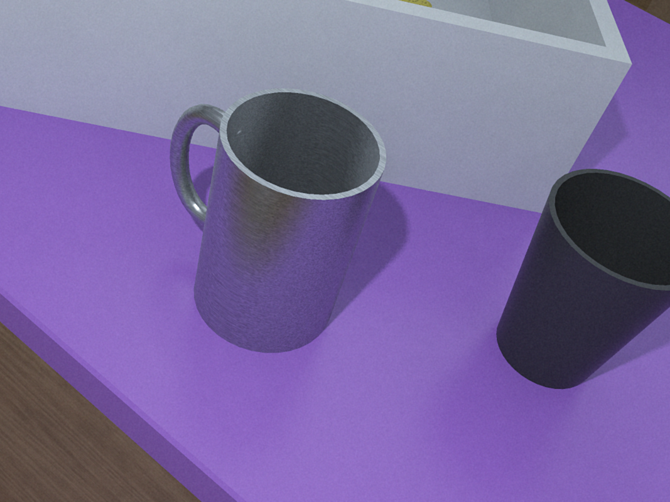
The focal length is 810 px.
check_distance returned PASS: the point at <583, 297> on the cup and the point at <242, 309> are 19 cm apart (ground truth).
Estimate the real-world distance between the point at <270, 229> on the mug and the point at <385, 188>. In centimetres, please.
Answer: 21.9 cm
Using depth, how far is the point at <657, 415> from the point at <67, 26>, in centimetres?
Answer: 46.1 cm
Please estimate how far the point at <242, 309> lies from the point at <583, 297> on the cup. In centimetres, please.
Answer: 19 cm
